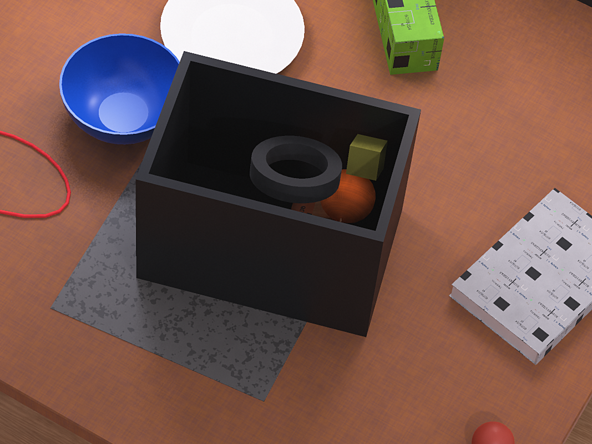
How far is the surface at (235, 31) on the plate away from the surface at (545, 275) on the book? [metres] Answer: 0.56 meters
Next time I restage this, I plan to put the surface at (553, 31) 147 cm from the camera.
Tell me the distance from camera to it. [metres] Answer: 2.84 meters
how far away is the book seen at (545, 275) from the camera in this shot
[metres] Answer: 2.58 meters
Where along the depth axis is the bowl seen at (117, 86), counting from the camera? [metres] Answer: 2.73 meters
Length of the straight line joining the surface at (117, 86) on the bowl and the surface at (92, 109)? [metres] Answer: 0.05 meters
